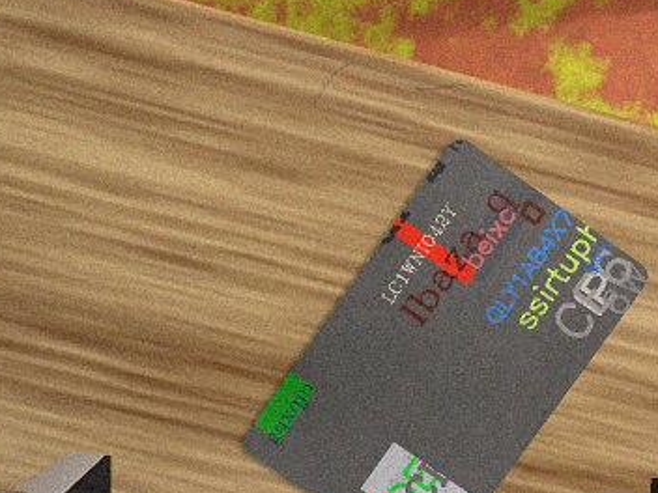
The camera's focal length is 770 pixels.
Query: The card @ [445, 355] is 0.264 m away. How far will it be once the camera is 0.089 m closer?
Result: 0.175 m.
